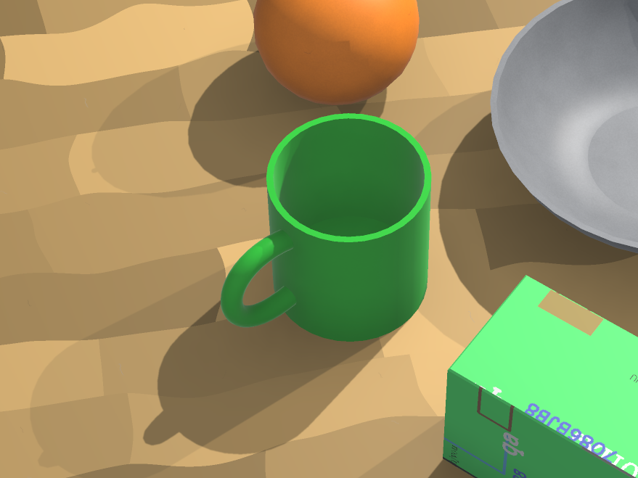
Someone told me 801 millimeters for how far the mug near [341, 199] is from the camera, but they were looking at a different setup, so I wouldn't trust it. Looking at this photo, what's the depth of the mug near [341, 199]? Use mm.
965 millimeters
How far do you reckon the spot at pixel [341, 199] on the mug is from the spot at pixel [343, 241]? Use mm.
90 millimeters
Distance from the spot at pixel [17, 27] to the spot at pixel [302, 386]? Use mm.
268 millimeters
